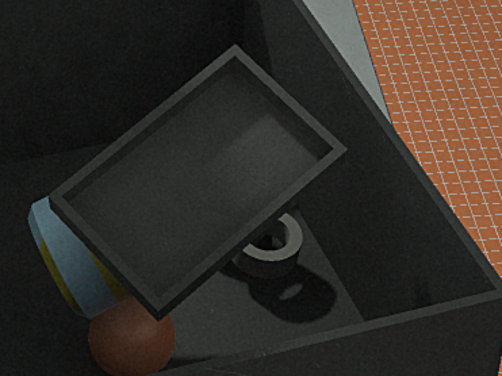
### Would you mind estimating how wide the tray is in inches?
4 inches

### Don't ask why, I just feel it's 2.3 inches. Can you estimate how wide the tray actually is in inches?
4 inches

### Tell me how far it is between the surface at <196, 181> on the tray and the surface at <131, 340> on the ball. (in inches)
4.5 inches

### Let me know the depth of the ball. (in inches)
39 inches

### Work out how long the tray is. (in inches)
6.2 inches

